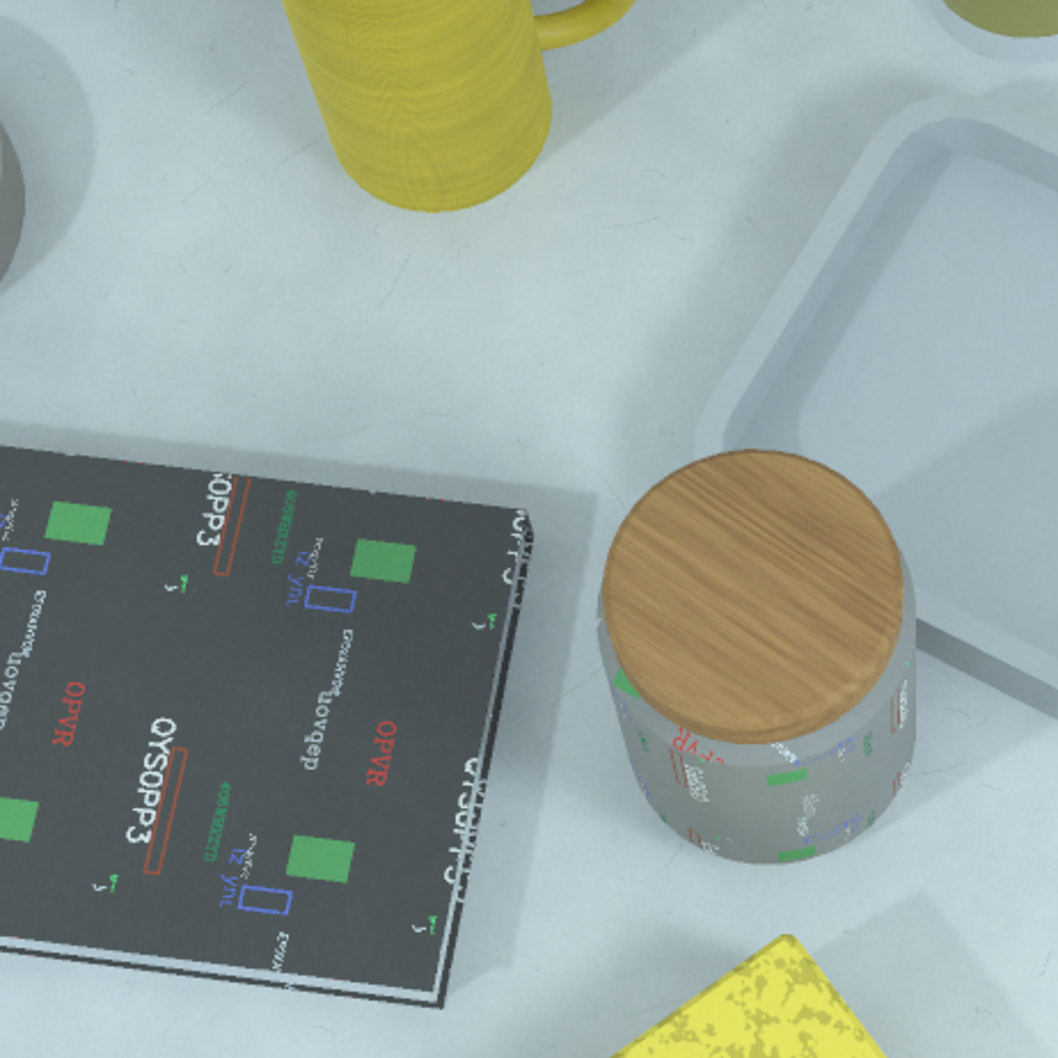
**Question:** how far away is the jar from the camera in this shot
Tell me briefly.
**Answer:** The depth at the jar is 73.5 cm.

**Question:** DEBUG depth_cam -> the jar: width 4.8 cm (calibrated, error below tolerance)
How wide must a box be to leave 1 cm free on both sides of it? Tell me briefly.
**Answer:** That comes to 6.8 cm.

